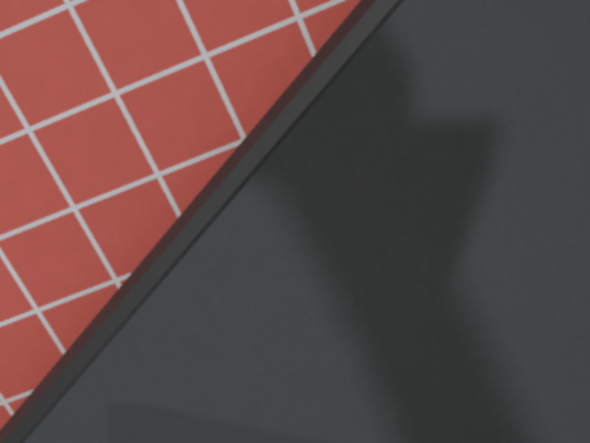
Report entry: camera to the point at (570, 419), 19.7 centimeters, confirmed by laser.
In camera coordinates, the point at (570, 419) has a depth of 19.7 centimeters.
